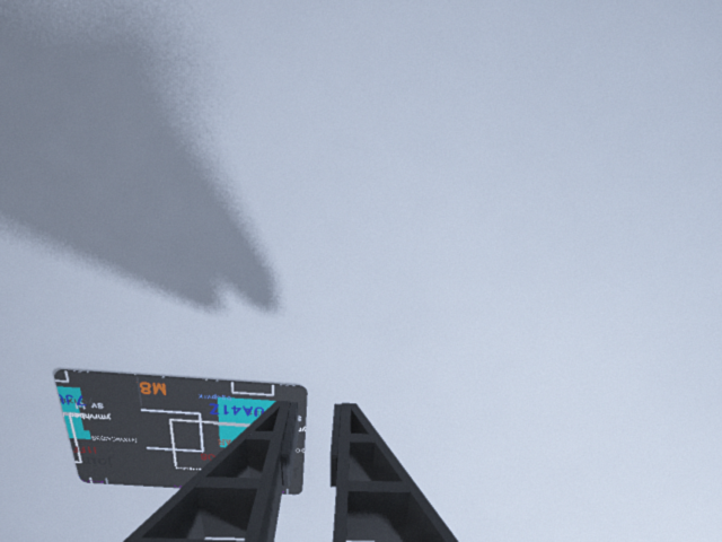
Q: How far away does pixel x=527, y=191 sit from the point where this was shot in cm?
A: roughly 12.8 centimeters
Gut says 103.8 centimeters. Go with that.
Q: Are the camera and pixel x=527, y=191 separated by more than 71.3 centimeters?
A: no
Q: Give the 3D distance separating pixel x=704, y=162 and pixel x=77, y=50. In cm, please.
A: roughly 16.7 centimeters
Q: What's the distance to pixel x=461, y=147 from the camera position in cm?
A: roughly 12.3 centimeters
